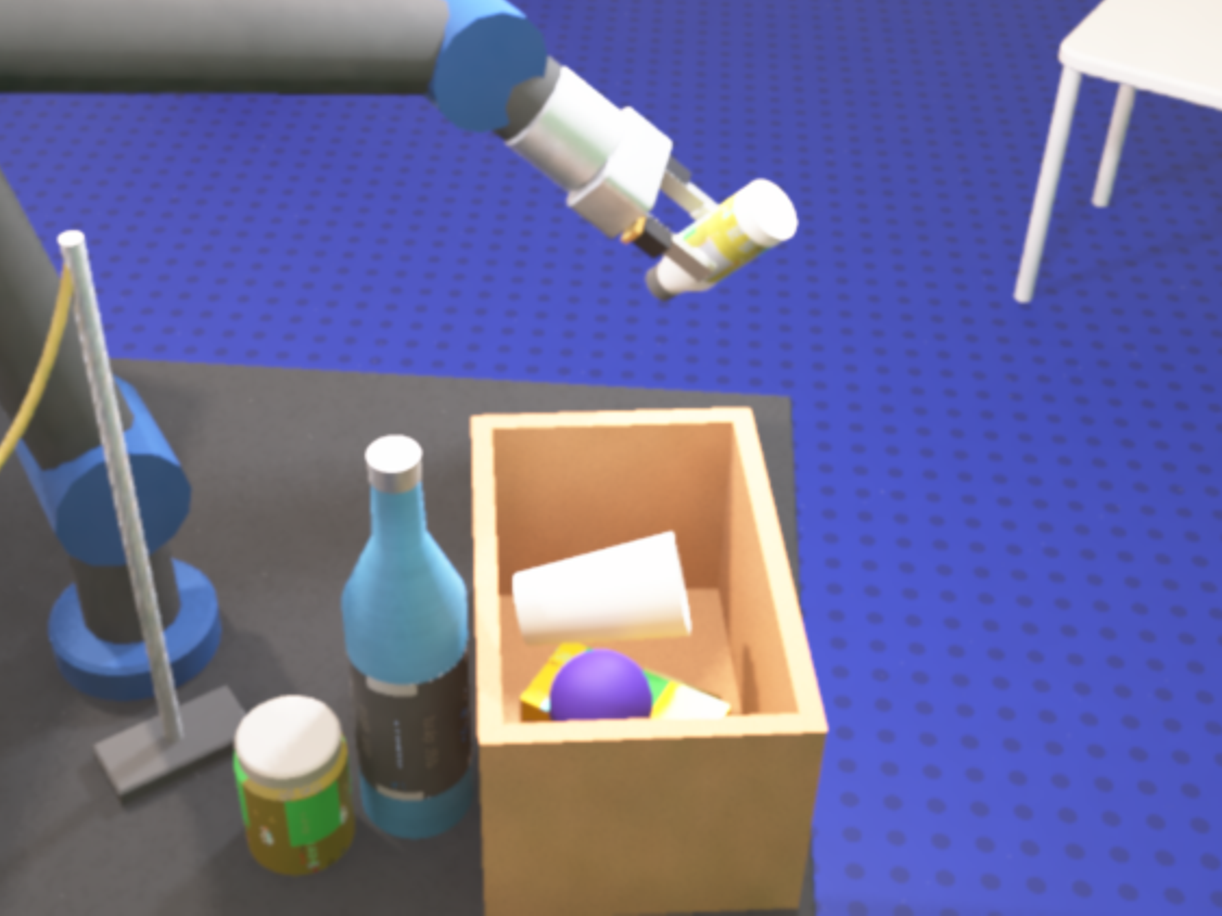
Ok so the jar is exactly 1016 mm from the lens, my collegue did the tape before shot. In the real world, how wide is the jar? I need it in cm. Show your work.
Distance from the camera ≈ 101.6 cm (given)
Opposite edges: (240, 792), (348, 779)
Size in the image = √((348 - 240)² + (792 - 779)²) = 109 px
Focal length ≈ 1620 px
Physical size = distance from the camera · size in the image / focal length = 101.6 · 109 / 1620 = 6.8 cm
